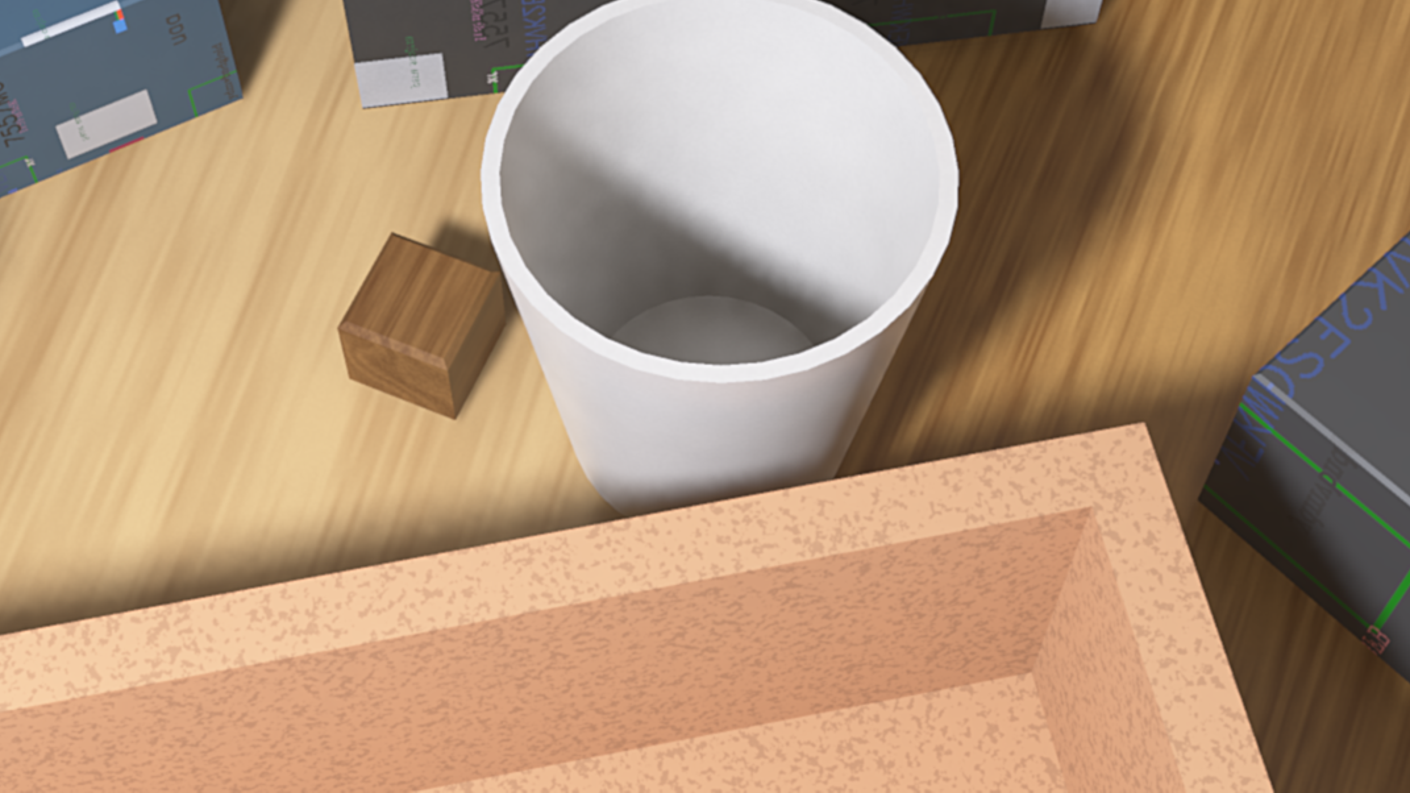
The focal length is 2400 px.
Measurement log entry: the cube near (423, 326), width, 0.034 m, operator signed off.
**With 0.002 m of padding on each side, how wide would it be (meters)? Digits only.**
0.038

